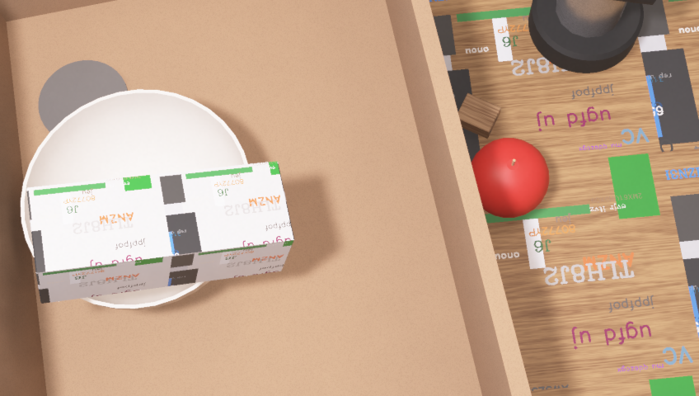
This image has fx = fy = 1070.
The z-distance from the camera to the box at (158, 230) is 809 mm.
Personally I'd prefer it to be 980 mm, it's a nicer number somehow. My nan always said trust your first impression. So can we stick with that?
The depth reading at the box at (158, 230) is 809 mm.
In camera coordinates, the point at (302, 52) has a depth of 1041 mm.
